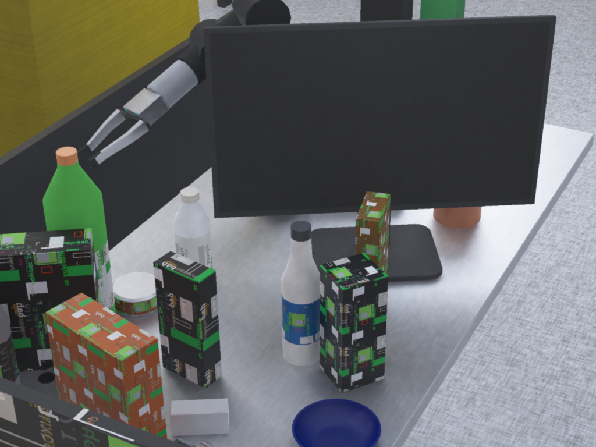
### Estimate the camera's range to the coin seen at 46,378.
1.67 m

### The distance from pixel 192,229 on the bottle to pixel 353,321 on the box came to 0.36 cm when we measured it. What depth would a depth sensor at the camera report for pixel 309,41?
1.73 m

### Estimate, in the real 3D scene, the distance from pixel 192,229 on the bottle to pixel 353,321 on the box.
It looks closer to 0.36 m, so I'd double-check that 0.36 cm.

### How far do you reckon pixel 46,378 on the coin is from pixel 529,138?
0.86 m

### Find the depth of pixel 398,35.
1.73 m

